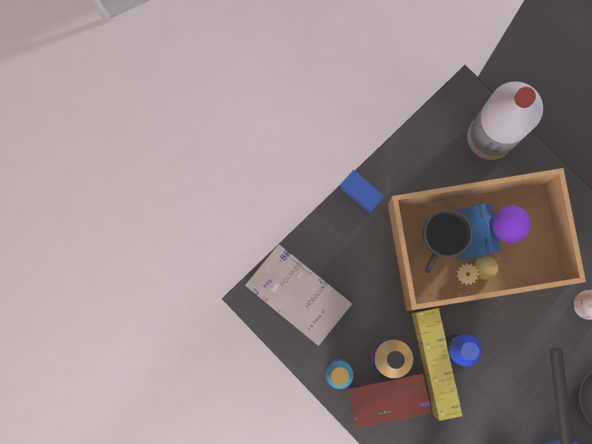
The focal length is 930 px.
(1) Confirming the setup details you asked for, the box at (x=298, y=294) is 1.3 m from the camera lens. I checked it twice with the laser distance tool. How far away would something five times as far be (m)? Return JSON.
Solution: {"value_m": 6.5}
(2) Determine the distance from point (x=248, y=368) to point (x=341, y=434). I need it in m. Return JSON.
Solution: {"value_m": 0.22}
